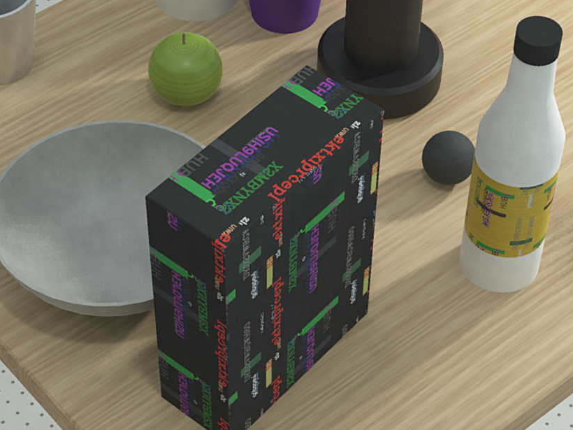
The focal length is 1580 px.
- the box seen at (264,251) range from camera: 38 inches
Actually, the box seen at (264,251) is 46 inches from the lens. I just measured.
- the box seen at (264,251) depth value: 46 inches
